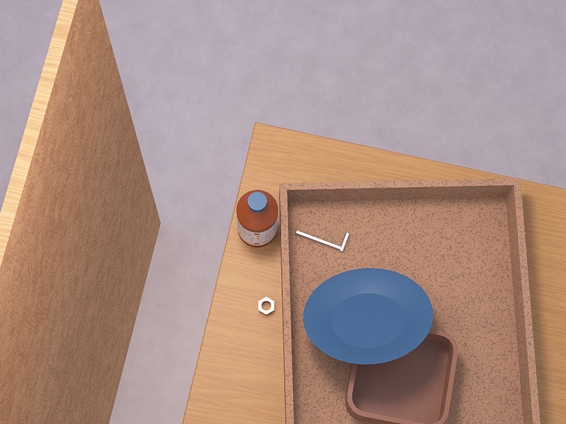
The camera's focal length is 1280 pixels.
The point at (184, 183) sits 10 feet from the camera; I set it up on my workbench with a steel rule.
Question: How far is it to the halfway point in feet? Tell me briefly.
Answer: It works out to 5 feet.

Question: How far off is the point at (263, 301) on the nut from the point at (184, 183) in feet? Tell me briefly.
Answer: It comes to 3.3 feet.

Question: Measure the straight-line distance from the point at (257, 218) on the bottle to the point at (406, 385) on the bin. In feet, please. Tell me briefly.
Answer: I get 1.2 feet.

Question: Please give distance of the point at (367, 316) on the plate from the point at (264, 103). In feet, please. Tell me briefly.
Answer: 3.9 feet

